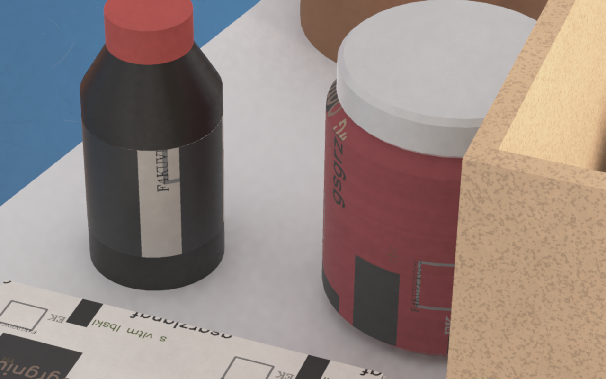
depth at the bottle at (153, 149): 669 mm
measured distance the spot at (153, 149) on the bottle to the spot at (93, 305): 56 mm
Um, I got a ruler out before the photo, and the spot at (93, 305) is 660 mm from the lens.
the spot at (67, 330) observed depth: 649 mm
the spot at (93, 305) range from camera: 660 mm
